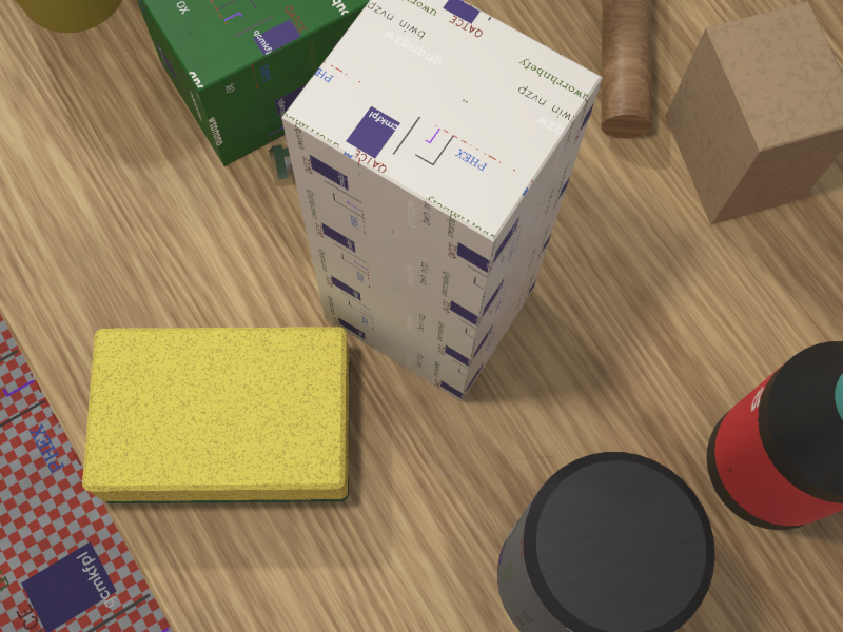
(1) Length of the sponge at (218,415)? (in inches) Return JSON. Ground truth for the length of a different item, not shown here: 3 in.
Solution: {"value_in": 4.4}
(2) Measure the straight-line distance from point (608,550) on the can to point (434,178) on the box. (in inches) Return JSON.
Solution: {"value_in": 5.6}
